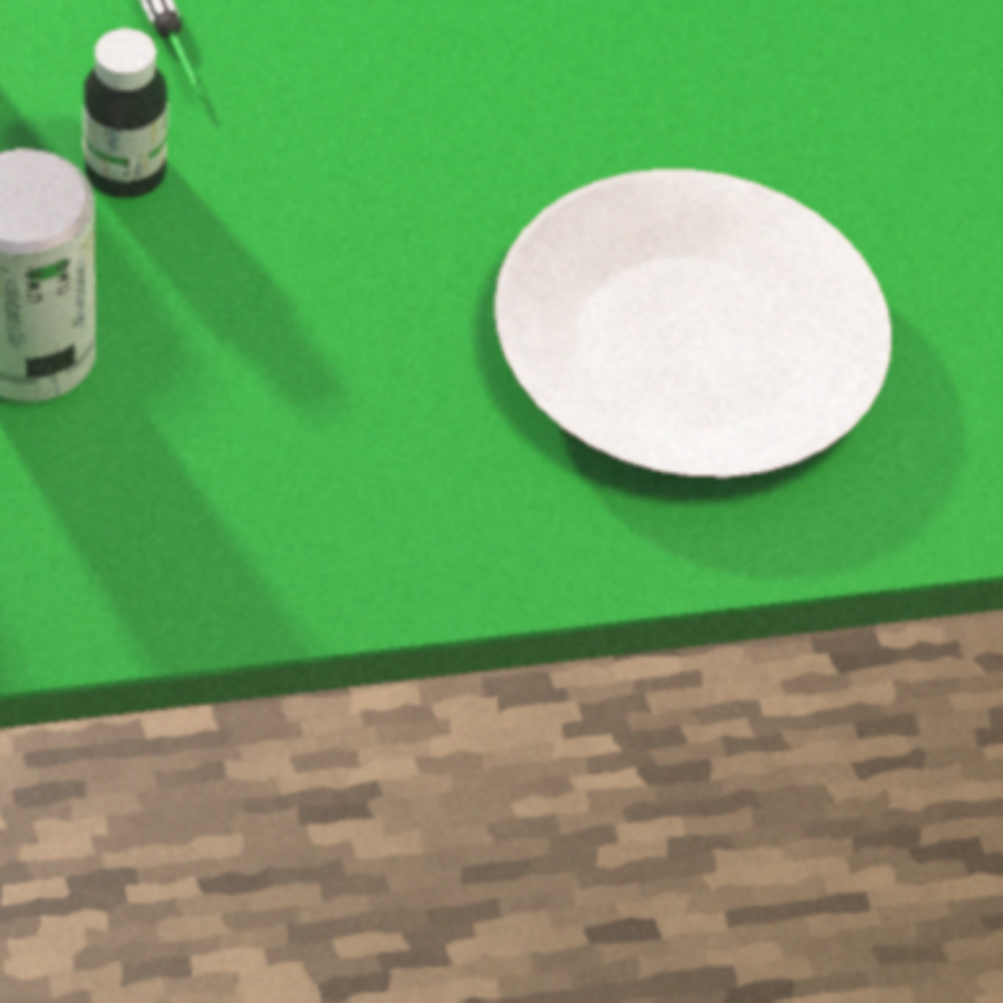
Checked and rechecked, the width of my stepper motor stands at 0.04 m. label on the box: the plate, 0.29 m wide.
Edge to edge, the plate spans 0.29 m.
